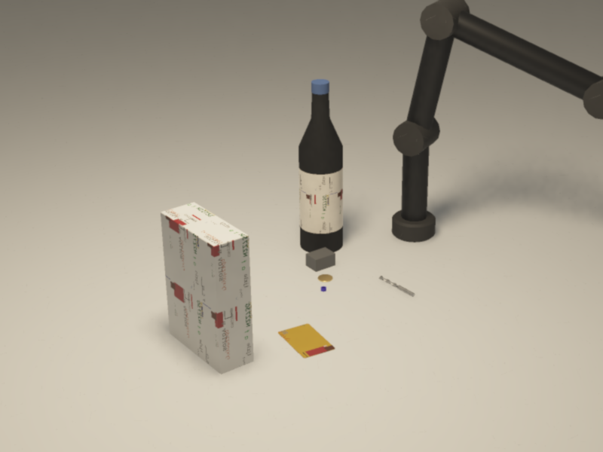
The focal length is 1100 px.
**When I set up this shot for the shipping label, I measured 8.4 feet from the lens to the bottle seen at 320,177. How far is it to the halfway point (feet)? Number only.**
4.2

